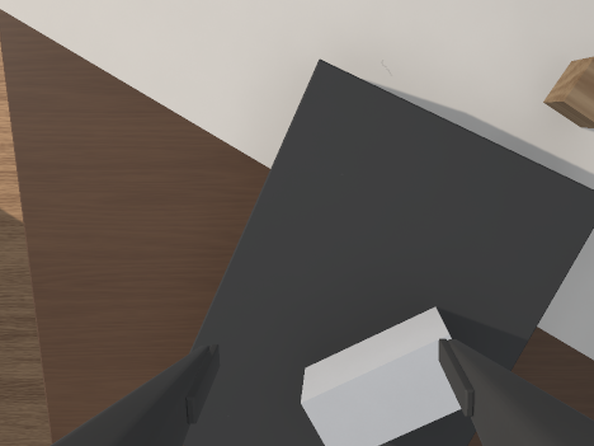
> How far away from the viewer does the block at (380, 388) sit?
8.3 inches
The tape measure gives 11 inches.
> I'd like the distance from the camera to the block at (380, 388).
11 inches
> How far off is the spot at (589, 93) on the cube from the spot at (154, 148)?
11 inches
